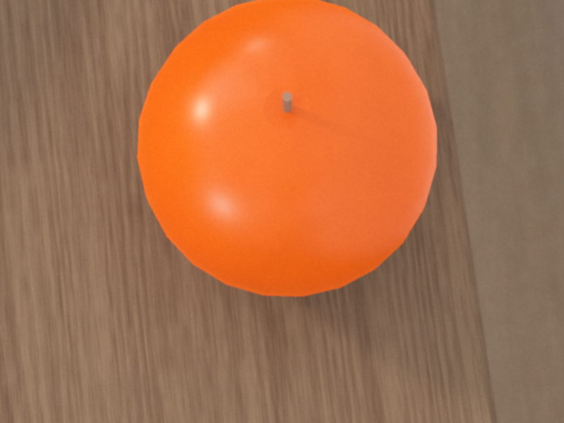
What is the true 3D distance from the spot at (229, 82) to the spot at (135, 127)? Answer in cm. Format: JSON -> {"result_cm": 8.1}
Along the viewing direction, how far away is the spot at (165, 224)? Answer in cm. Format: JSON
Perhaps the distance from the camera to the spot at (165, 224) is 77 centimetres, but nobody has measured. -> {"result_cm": 41.6}
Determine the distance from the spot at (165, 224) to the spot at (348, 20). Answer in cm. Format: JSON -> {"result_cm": 7.4}
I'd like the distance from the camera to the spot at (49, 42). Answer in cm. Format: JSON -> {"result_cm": 47.7}
